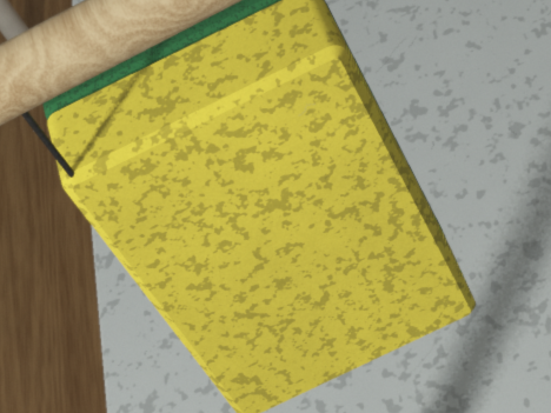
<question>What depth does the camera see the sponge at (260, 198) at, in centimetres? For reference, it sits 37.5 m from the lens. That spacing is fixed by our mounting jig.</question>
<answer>It looks closer to 37.5 cm, so I'd double-check that 37.5 m.</answer>
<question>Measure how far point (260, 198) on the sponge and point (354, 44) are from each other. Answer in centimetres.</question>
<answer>~40.3 cm</answer>
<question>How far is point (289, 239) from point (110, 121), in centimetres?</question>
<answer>~5.3 cm</answer>
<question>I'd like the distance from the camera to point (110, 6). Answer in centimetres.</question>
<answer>~32.7 cm</answer>
